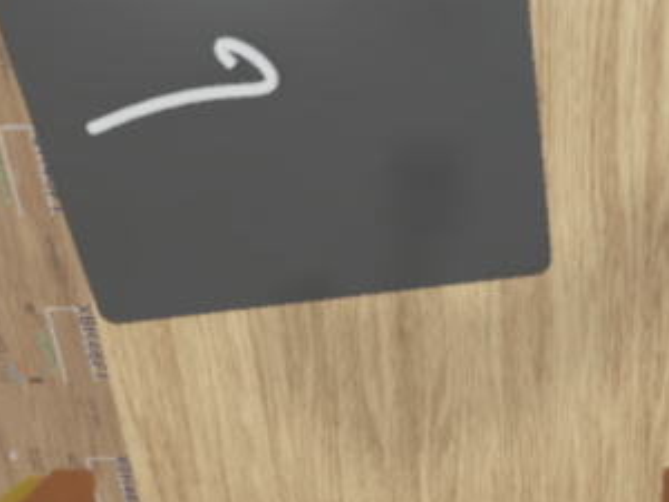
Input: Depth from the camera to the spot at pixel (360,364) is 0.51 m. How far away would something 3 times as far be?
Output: 1.53 m
